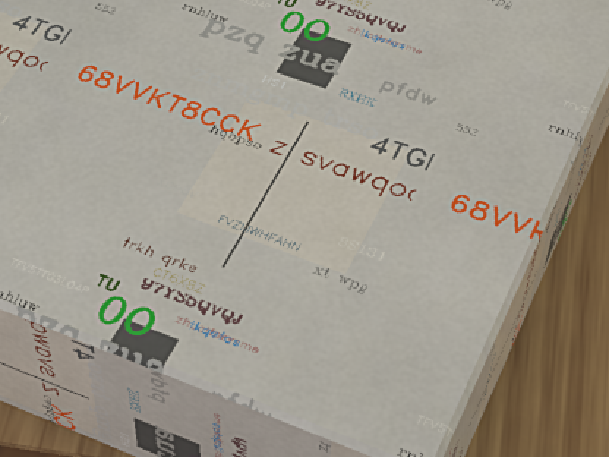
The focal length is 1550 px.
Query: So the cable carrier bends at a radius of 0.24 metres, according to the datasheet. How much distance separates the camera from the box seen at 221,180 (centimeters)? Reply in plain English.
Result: The camera depth at the box seen at 221,180 is 19.5 cm.
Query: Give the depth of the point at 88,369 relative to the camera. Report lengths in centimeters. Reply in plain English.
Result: Seen from the camera, the point at 88,369 lies at a depth of 18.5 cm.
